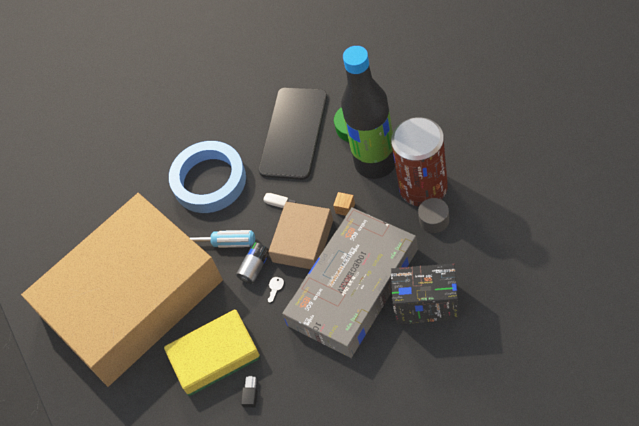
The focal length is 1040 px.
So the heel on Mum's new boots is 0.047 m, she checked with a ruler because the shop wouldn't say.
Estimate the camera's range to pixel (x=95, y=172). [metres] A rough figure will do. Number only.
1.5
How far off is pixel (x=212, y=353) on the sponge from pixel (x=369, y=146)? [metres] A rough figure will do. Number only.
0.3
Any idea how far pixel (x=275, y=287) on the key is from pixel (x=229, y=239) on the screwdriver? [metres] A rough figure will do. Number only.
0.1
